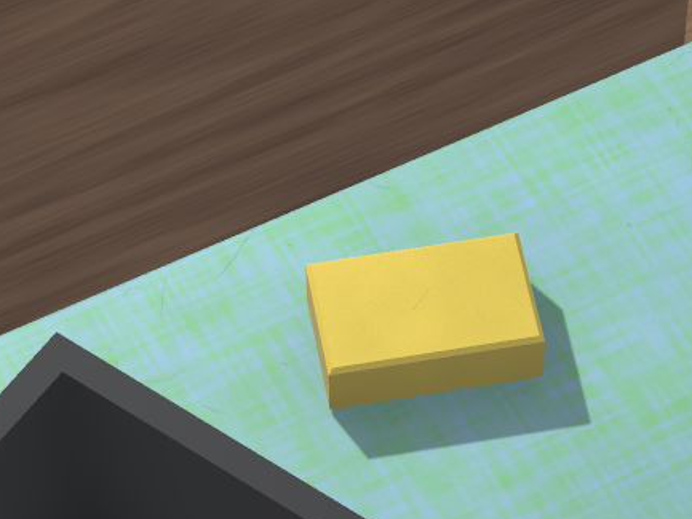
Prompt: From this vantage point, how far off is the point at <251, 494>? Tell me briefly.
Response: 907 mm, roughly.

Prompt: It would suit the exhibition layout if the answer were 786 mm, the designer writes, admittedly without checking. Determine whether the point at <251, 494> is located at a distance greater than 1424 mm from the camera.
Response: no

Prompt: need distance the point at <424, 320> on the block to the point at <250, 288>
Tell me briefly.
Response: Looks like 55 mm.

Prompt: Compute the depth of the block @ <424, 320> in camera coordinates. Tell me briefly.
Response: About 998 mm.

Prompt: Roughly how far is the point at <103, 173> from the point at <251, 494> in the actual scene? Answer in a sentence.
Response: It comes to 649 mm.

